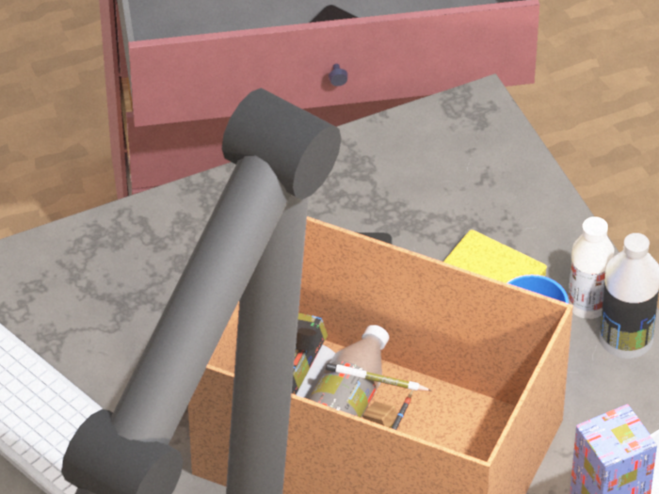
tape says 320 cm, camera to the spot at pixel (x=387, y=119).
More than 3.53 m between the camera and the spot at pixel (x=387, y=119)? no
